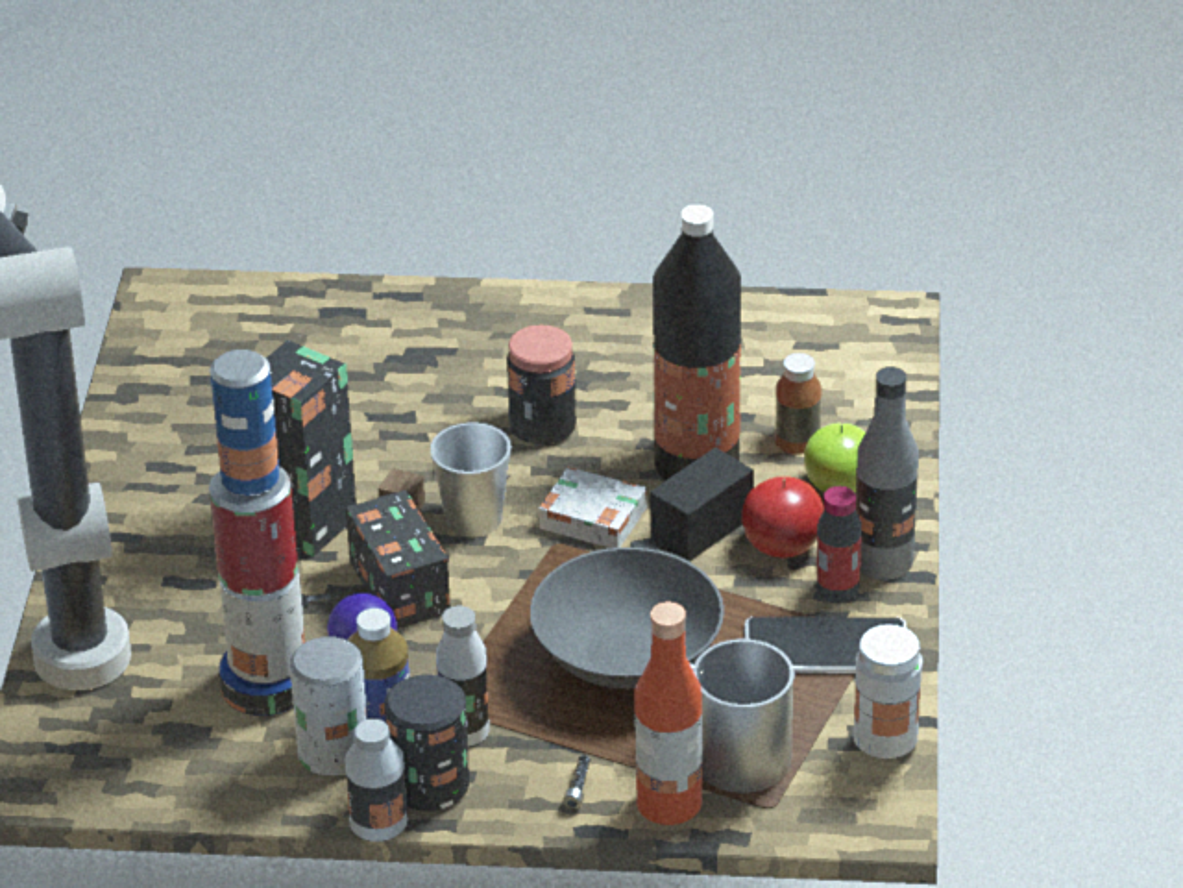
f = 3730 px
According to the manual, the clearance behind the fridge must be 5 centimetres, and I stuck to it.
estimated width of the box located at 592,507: 9 centimetres
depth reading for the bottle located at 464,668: 344 centimetres
